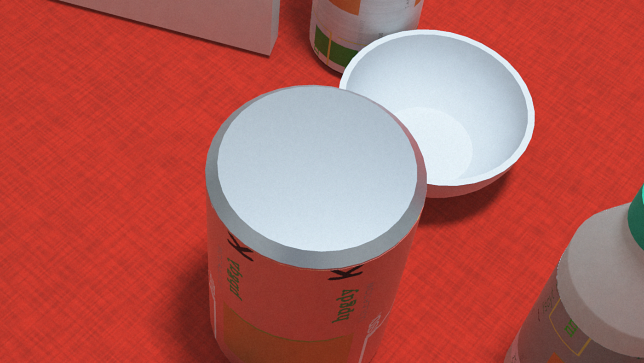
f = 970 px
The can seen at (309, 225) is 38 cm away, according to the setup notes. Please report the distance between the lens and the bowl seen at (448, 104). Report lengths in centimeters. 58.5
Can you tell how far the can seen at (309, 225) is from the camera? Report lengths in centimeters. 38
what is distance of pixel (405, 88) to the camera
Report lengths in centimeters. 58.4
